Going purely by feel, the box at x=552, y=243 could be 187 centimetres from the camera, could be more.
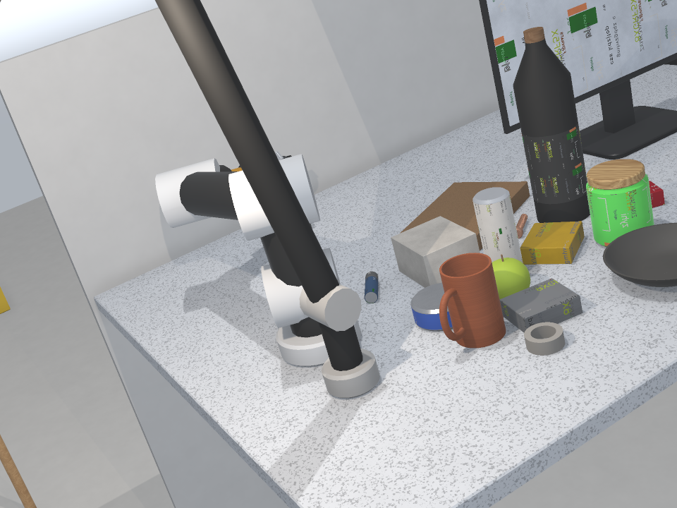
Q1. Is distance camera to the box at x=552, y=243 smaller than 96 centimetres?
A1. No.

